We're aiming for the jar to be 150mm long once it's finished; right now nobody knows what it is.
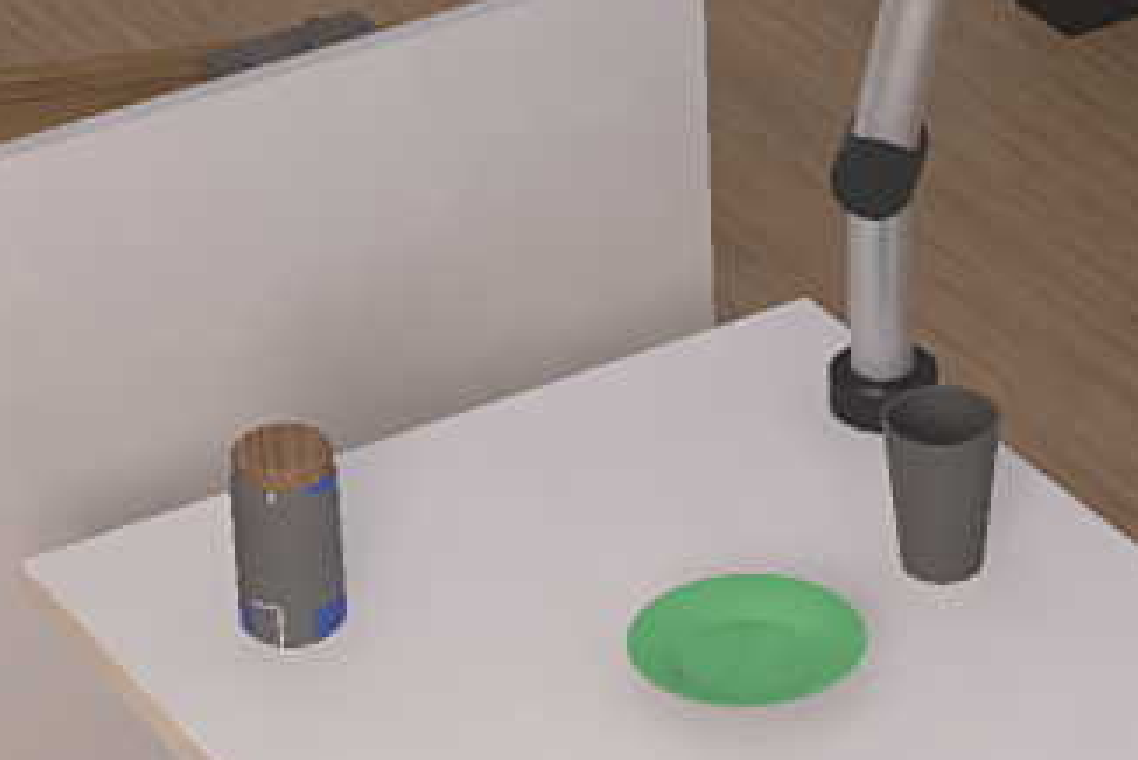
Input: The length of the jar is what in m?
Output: Probably 0.14 metres.
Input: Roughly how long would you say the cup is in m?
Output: Roughly 0.13 metres.
